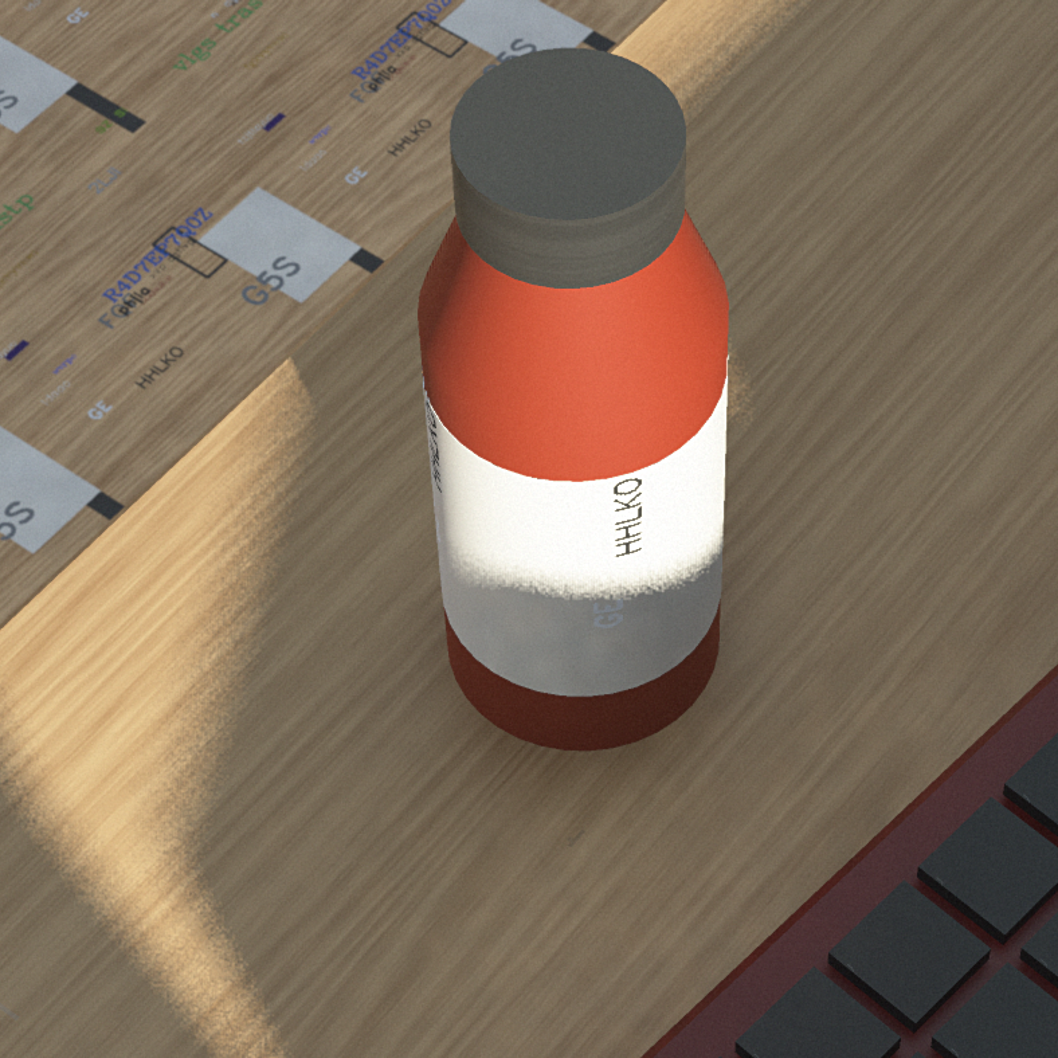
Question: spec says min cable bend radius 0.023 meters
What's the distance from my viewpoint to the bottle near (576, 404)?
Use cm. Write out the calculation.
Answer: Real span: about 4.1 cm
Edges: (424, 398), (725, 398)
Apparent span = 725 - 424 = 301 px
Focal length: about 3230 px
Distance = focal length * real span / apparent span = 3230 * 4.1 / 301 = 44.0 cm
